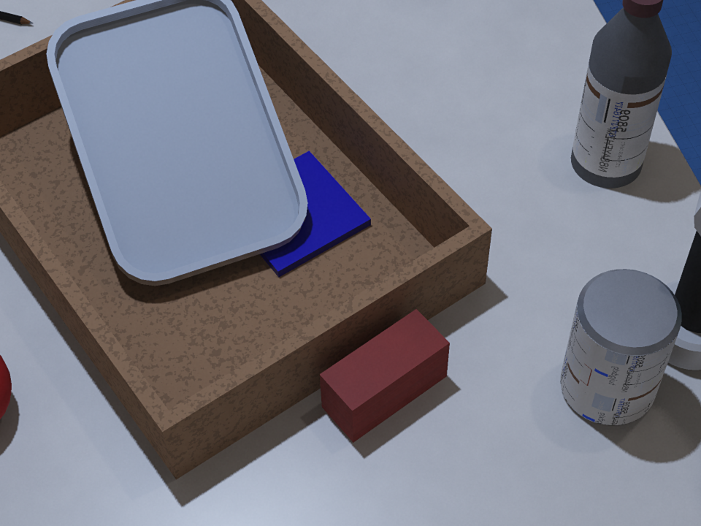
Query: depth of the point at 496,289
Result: ~1040 millimeters
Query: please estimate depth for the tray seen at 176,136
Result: ~1064 millimeters
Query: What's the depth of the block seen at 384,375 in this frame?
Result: ~937 millimeters
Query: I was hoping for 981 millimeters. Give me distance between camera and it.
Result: ~937 millimeters
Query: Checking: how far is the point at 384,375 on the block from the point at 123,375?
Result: ~191 millimeters
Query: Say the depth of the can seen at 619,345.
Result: ~878 millimeters
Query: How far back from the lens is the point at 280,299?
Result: ~1035 millimeters
